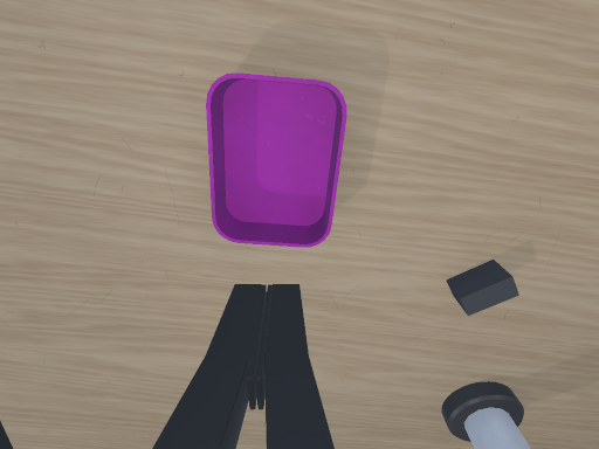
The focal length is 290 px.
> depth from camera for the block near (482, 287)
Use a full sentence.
Along the camera's viewing axis, the block near (482, 287) is 26.2 centimeters out.
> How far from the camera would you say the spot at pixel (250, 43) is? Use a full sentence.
The camera sees the spot at pixel (250, 43) at a depth of 20.5 centimeters.
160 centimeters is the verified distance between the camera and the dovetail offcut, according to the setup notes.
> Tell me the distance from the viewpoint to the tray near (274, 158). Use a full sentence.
The camera sees the tray near (274, 158) at a depth of 23.6 centimeters.
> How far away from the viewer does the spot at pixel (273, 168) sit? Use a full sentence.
The distance from the camera to the spot at pixel (273, 168) is 24 centimeters.
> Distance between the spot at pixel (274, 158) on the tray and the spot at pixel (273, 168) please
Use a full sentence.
The direct distance between the spot at pixel (274, 158) on the tray and the spot at pixel (273, 168) works out to 0.9 centimeters.
